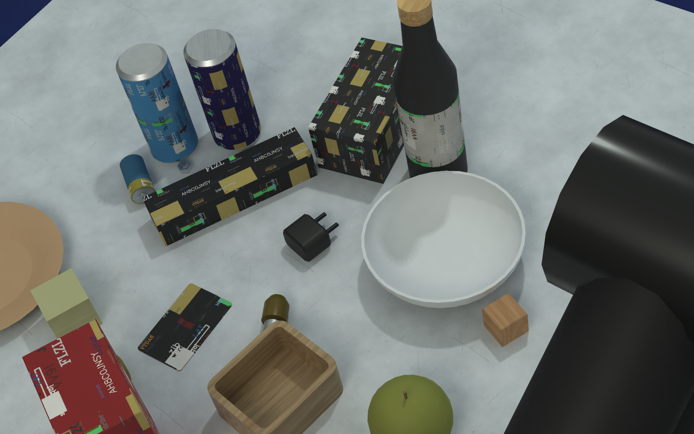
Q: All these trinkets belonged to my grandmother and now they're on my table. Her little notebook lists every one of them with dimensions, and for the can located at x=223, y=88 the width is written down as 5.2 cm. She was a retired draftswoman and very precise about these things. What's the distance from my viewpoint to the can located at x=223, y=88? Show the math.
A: Real span: about 5.2 cm (from the question)
Edge pixels: (199, 97), (247, 81)
Span in the image = sqrt((247 - 199)^2 + (97 - 81)^2) = 51 px
Focal length: about 1220 px
Depth = focal length * real span / span in the image = 1220 * 5.2 / 51 = 124.4 cm
